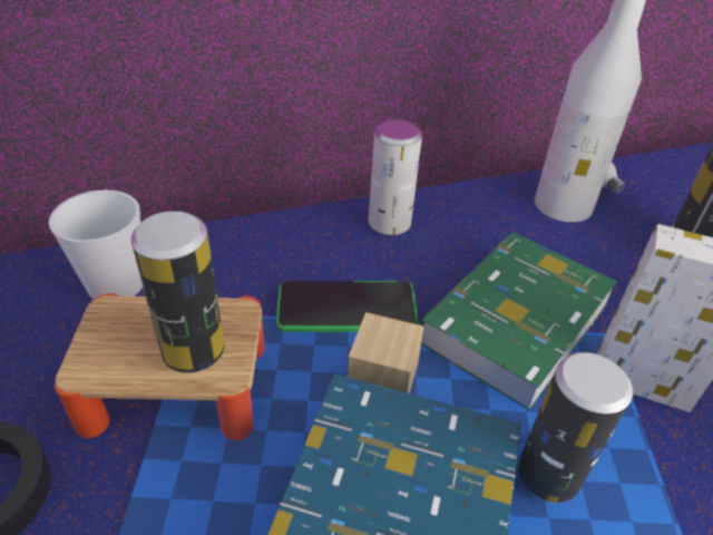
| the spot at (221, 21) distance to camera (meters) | 0.761 |
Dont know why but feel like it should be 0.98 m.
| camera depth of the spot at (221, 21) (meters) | 0.761 |
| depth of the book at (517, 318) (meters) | 0.611 |
